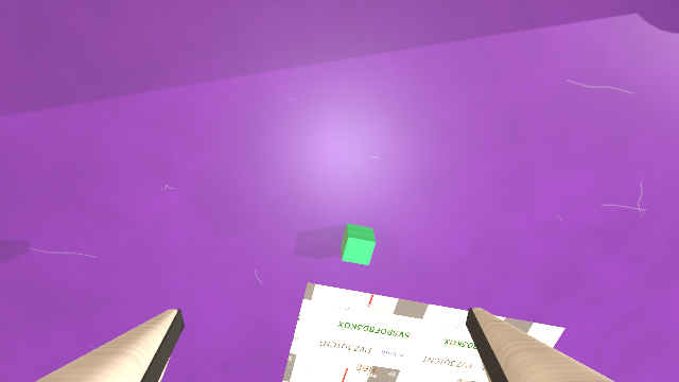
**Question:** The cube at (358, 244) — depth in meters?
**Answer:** 0.228

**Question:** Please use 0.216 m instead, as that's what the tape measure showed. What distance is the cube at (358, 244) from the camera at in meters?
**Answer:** 0.216

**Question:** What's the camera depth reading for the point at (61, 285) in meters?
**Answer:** 0.242

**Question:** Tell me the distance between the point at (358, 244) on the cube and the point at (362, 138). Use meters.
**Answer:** 0.063

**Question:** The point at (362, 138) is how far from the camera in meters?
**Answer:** 0.207

